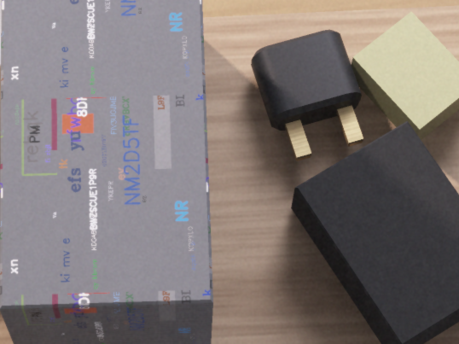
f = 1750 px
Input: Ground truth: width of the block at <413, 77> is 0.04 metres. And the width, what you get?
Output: 0.04 metres
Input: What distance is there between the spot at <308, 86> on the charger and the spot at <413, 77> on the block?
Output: Approximately 0.04 metres
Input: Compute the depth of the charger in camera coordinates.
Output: Approximately 0.65 metres
